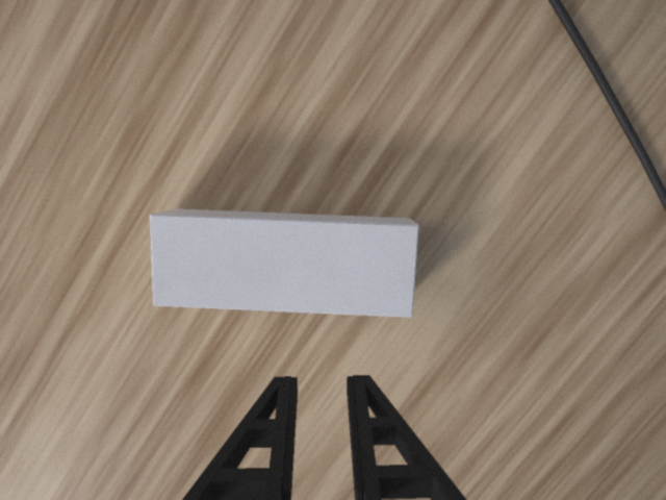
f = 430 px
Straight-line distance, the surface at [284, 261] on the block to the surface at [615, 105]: 6.1 in.
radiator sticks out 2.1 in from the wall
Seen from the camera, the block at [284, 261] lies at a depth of 6.9 in.
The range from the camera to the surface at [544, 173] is 7.6 in.
